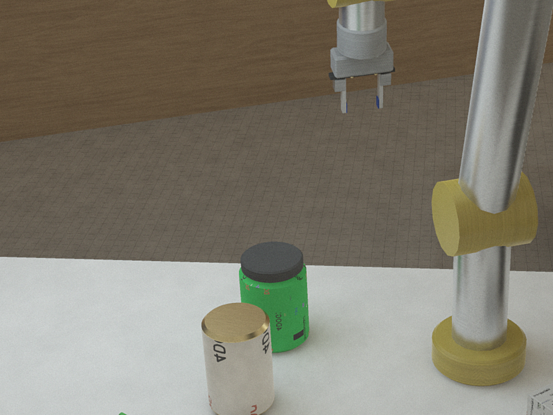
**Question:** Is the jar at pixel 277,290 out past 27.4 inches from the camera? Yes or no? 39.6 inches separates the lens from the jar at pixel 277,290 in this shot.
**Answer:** yes

